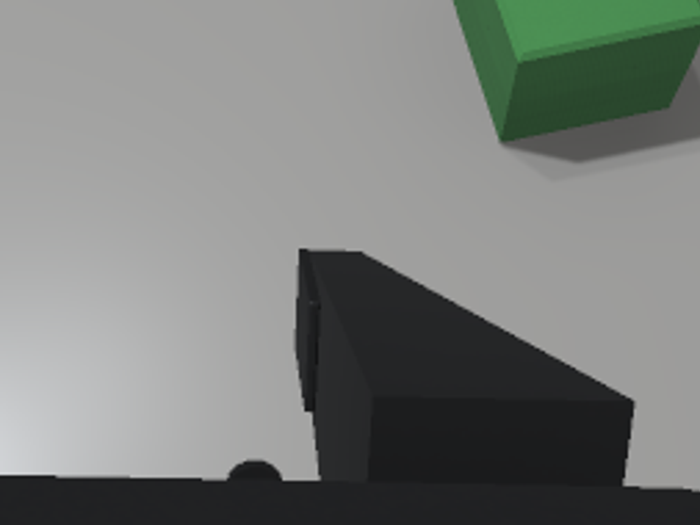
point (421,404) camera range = 10.3 cm
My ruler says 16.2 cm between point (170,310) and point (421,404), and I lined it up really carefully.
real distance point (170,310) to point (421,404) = 16.2 cm
